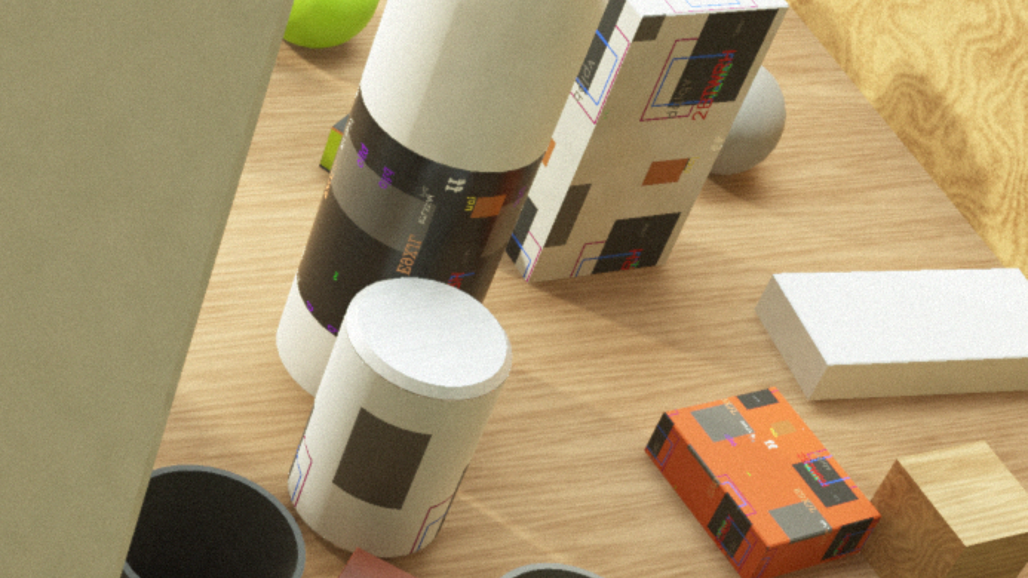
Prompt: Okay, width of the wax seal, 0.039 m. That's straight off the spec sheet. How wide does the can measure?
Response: approximately 0.072 m

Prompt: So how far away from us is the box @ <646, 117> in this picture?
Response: approximately 1.144 m

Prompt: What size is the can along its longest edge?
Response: approximately 0.125 m

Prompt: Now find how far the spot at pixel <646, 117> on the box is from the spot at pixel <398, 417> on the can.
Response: approximately 0.26 m

